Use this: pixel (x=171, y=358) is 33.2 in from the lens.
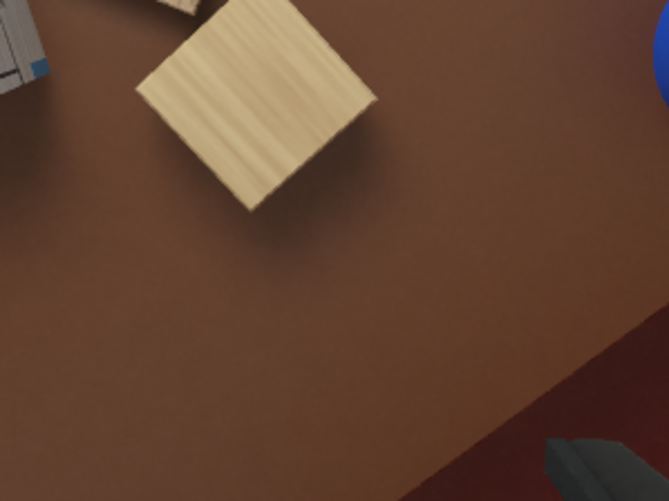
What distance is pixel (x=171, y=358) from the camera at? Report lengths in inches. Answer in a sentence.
The stated value is 33.2 in.
